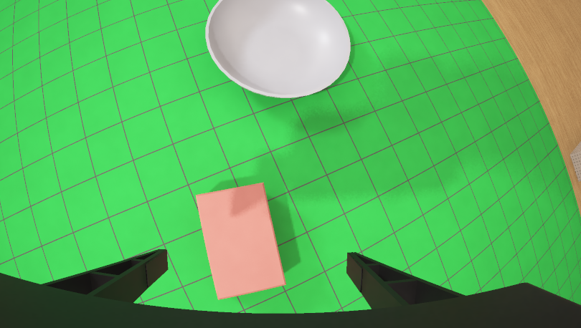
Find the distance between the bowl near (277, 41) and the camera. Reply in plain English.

The distance between the lens and the bowl near (277, 41) is 32.9cm.

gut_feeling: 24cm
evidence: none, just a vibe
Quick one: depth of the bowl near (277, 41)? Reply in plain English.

The depth at the bowl near (277, 41) is 32.9cm.

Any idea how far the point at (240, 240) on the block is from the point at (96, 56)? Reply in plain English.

Measured point to point, the point at (240, 240) on the block and the point at (96, 56) are 25.8cm apart.

